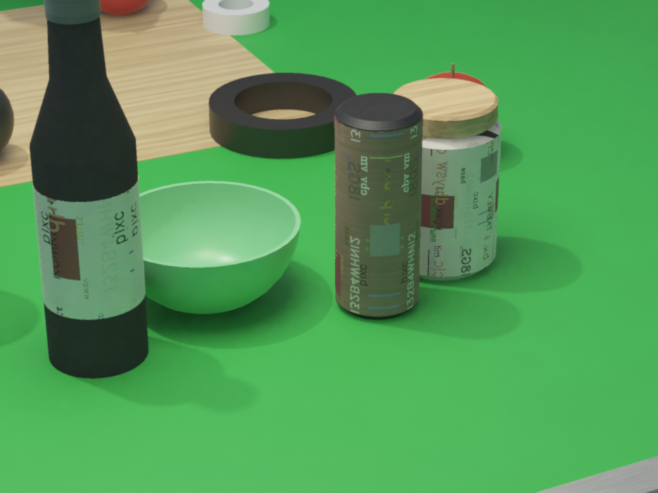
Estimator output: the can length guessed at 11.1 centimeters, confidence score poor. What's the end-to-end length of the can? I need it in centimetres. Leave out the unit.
14
